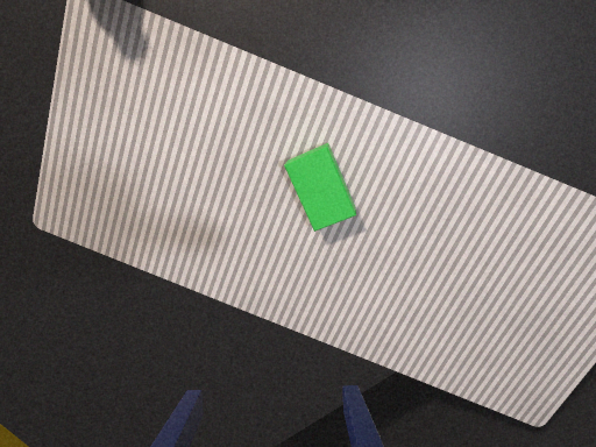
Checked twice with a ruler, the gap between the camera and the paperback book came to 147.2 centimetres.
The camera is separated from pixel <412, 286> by 44.8 centimetres.
